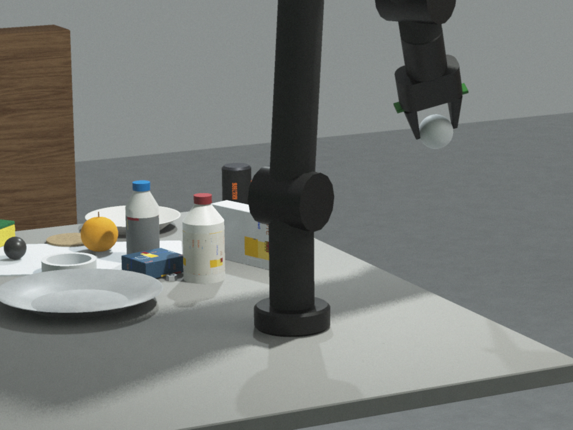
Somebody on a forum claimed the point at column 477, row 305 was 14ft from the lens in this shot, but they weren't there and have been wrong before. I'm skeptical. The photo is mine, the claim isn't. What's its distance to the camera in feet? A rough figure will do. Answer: 19ft
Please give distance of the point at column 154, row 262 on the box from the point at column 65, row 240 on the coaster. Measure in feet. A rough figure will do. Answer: 1ft
